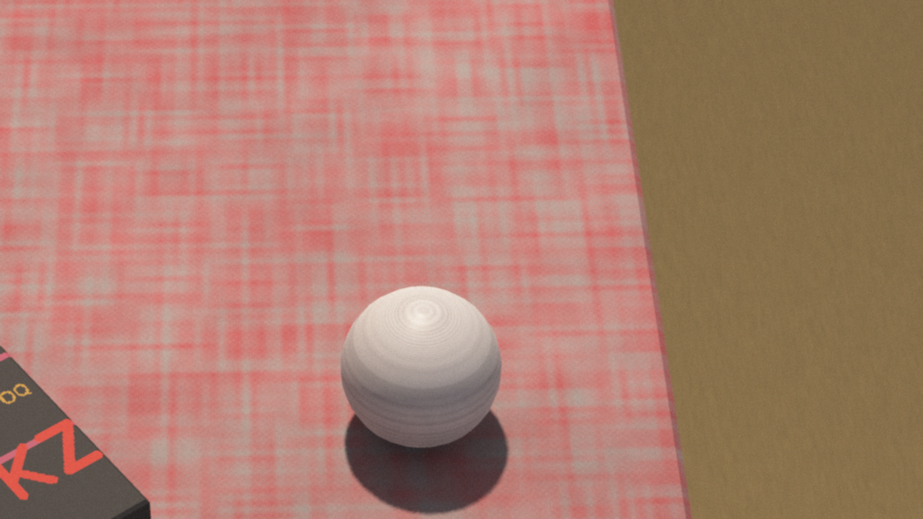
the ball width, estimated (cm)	4.2
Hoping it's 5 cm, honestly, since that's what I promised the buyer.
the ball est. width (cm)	4.2
